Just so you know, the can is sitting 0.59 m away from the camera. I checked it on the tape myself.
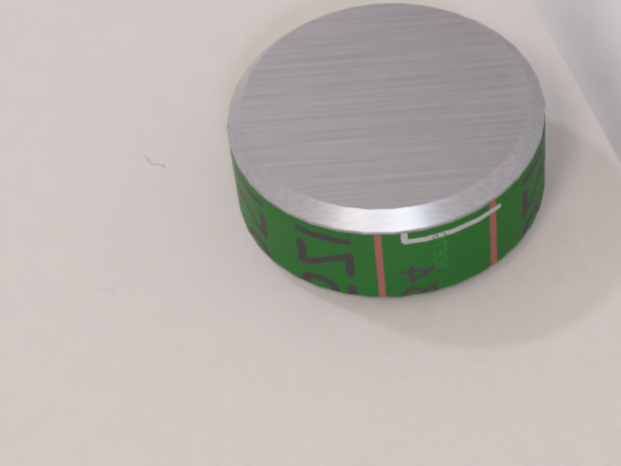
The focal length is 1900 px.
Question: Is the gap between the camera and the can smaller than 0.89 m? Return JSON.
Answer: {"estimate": true}

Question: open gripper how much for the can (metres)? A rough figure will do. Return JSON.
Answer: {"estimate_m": 0.1}

